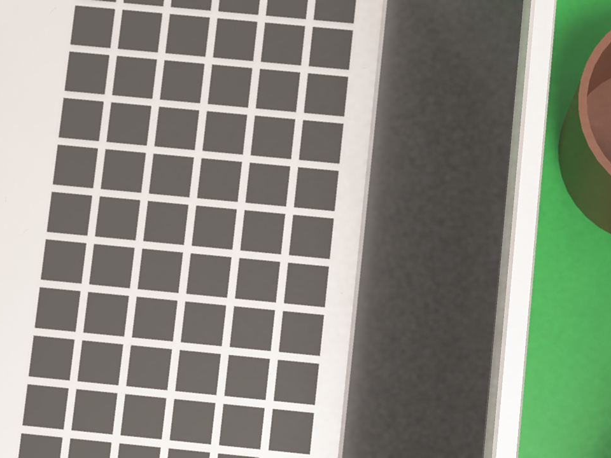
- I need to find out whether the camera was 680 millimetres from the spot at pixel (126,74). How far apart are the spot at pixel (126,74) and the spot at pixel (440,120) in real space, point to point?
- 161 millimetres
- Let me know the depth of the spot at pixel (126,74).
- 842 millimetres
